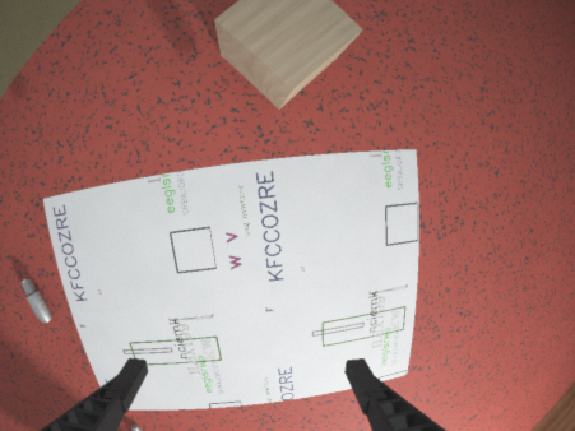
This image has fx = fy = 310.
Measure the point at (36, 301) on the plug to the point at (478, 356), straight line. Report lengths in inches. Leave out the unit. 17.4
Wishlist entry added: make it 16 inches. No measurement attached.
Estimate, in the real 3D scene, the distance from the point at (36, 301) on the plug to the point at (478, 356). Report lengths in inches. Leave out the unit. 17.4
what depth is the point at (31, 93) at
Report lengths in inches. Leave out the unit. 6.9
